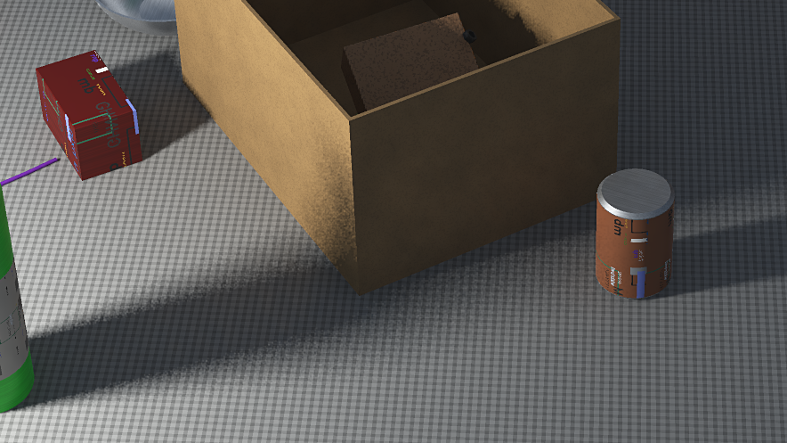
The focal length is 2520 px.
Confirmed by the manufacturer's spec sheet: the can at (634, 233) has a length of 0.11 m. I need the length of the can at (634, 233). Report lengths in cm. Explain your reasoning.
Physical size = 11.0 cm (your figure)
Answer: 11.0 cm
